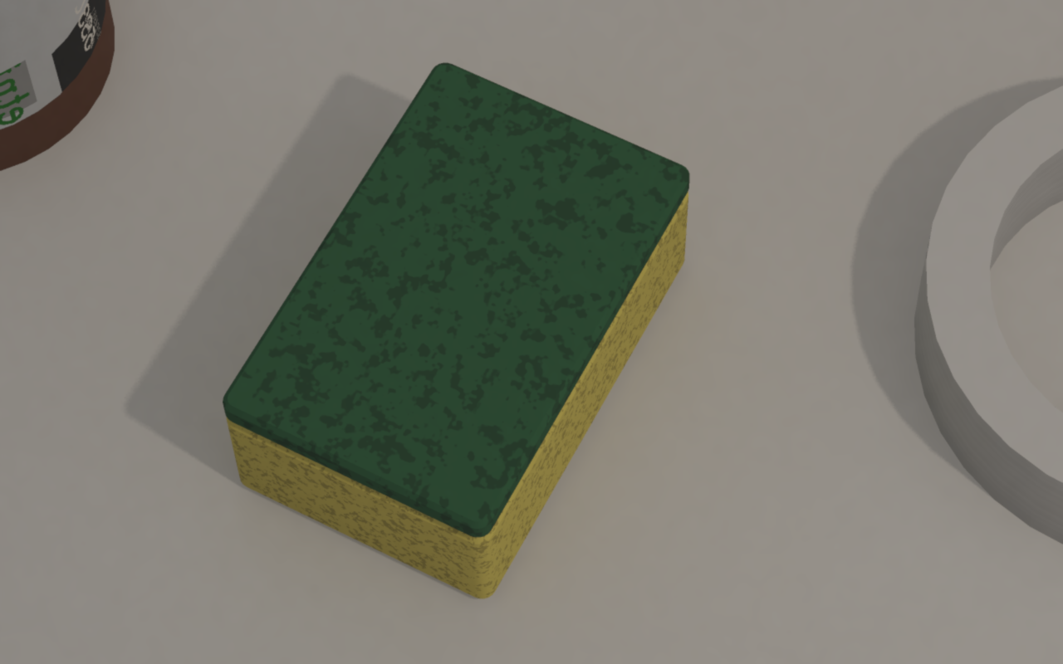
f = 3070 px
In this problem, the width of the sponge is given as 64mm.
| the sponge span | 93mm |
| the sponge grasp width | 64mm |
